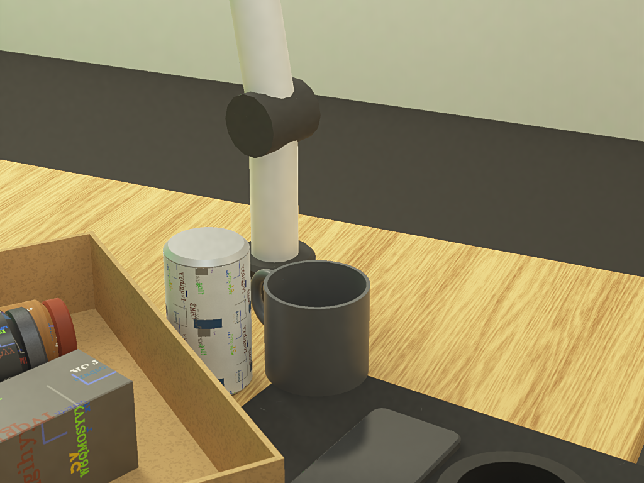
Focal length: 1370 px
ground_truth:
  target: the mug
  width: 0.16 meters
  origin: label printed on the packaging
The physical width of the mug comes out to 0.16 meters.
